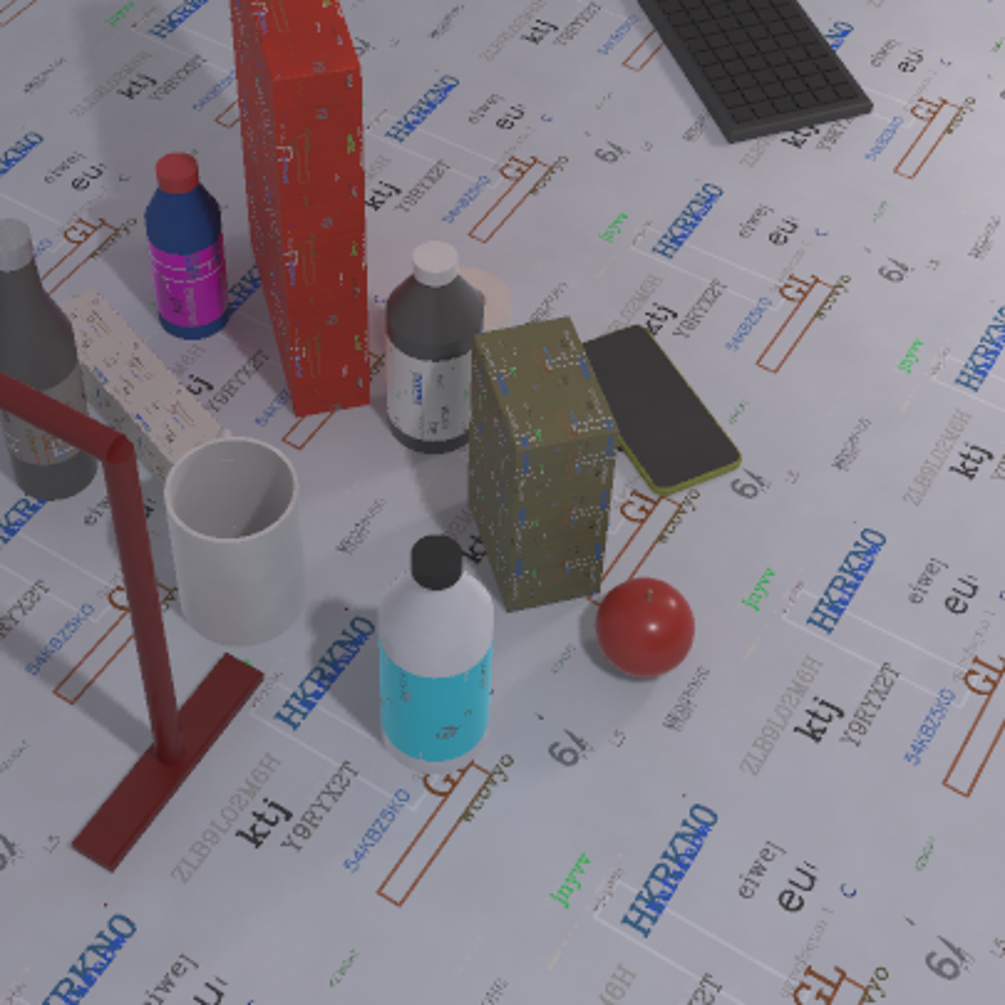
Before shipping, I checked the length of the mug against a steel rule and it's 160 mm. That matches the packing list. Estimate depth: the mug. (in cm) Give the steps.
Physical size = 16.0 cm (from the question)
Opposite edges: (222, 430), (253, 643)
Size in the image = √((253 - 222)² + (643 - 430)²) = 215 px
Focal length ≈ 1940 px
Distance from the camera = focal length · physical size / size in the image = 1940 · 16.0 / 215 = 144.4 cm
